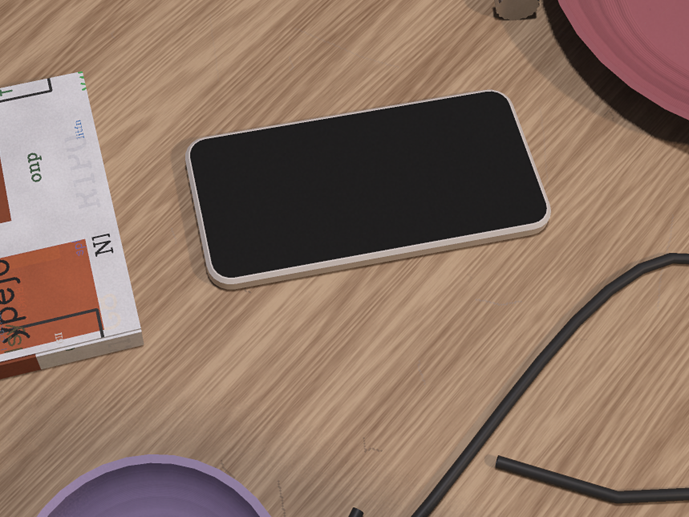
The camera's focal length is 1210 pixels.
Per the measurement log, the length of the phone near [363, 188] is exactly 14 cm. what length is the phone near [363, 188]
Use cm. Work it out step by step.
Actual size ≈ 14.0 cm (as stated)
There's nothing to calculate: the length is 14.0 cm.
